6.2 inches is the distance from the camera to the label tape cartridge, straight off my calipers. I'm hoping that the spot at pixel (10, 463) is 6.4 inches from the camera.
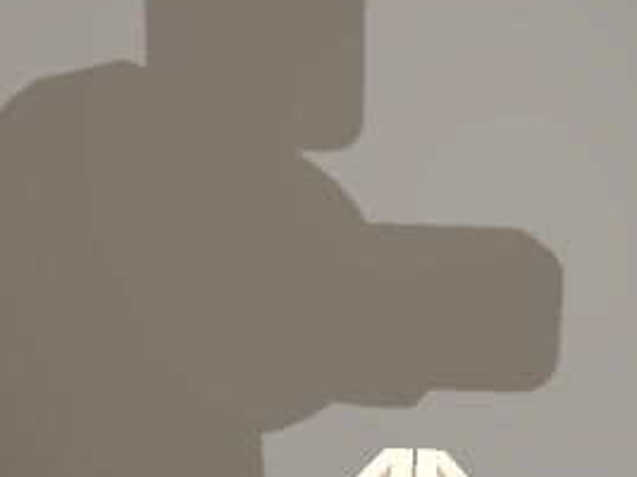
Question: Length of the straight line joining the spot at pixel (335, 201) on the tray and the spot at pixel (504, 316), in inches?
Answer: The 3D distance between the spot at pixel (335, 201) on the tray and the spot at pixel (504, 316) comes to 1.6 inches.

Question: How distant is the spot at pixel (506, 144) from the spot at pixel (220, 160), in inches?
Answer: The straight-line distance between the spot at pixel (220, 160) and the spot at pixel (506, 144) is 2.2 inches.

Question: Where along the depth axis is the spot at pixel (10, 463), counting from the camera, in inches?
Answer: Seen from the camera, the spot at pixel (10, 463) lies at a depth of 6.8 inches.

